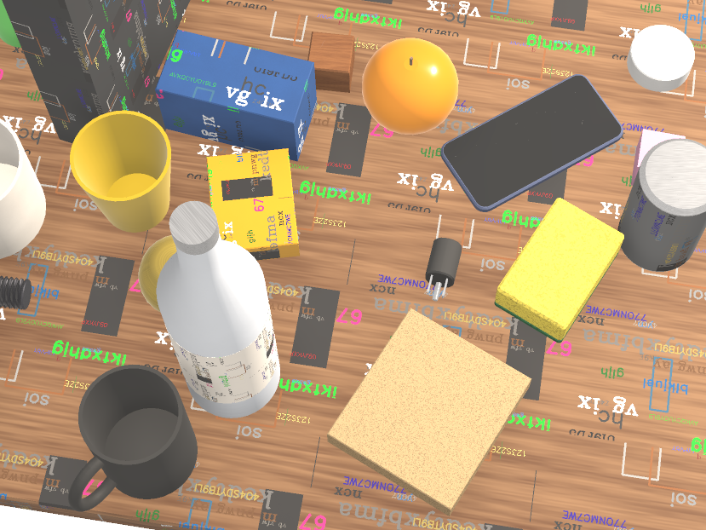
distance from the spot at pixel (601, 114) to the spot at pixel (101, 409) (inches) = 19.4
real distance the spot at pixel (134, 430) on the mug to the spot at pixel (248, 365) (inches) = 5.8
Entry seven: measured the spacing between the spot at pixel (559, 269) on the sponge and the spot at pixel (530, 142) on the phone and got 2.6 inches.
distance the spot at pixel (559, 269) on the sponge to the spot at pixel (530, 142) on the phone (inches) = 2.6
